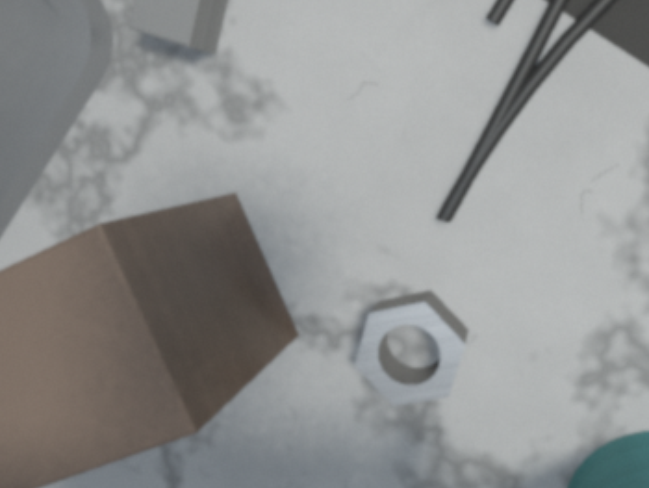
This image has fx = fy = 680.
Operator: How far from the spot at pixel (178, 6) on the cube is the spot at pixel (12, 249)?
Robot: approximately 9.7 cm
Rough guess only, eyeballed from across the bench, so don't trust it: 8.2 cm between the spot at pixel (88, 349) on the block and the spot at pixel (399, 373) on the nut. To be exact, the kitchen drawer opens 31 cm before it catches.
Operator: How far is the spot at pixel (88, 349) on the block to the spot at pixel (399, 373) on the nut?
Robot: approximately 8.1 cm
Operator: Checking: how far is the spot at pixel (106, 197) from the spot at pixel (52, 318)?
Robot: approximately 7.4 cm
